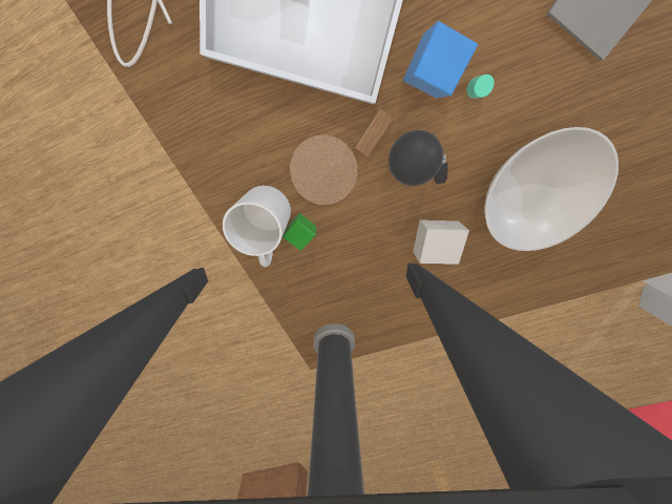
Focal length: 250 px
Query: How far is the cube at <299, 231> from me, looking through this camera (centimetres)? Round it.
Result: 39 centimeters.
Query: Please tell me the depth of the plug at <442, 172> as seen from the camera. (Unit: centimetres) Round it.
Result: 38 centimeters.
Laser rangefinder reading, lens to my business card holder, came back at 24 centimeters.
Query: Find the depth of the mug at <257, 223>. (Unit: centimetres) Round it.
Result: 42 centimeters.
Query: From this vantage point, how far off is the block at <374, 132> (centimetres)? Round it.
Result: 35 centimeters.
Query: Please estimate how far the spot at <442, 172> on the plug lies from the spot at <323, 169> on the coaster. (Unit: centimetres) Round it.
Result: 18 centimeters.
